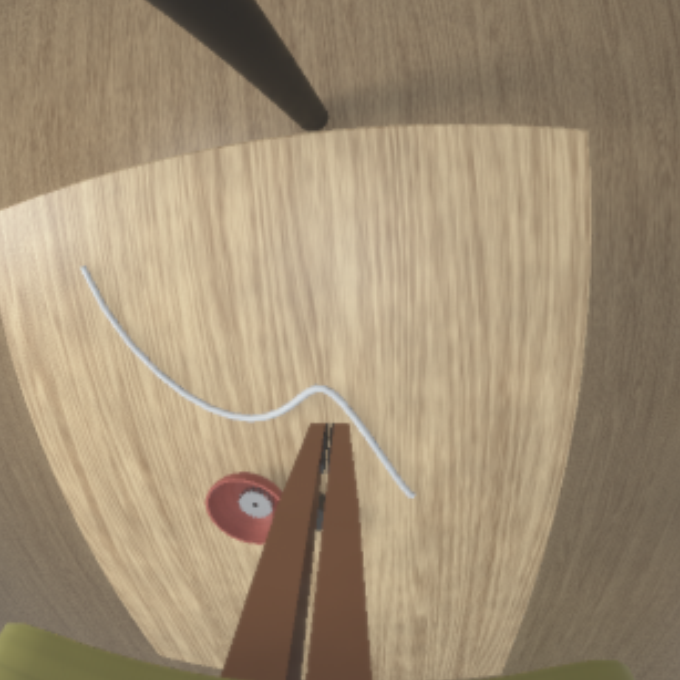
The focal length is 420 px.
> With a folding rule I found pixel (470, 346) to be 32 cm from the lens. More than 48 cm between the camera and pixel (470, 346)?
no
